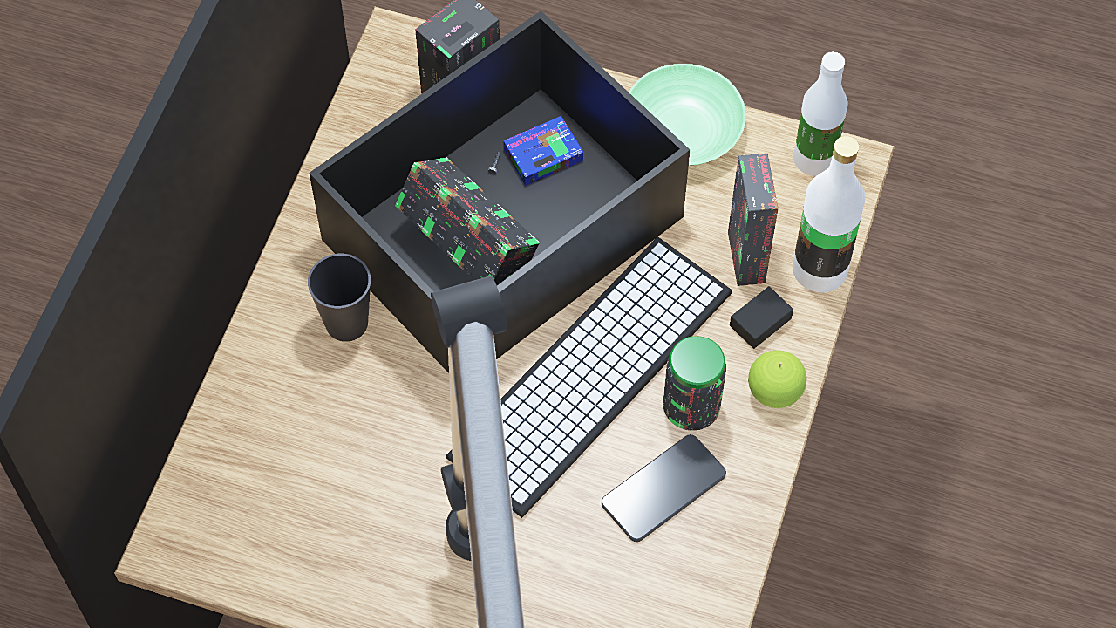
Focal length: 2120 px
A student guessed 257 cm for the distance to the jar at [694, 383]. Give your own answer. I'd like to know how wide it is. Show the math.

Depth ≈ 268.1 cm
Endpoints: (665, 379), (723, 387)
Apparent size = √((723 - 665)² + (387 - 379)²) = 59 px
Real size = depth × apparent size / focal length = 268.1 × 59 / 2120 = 7.5 cm
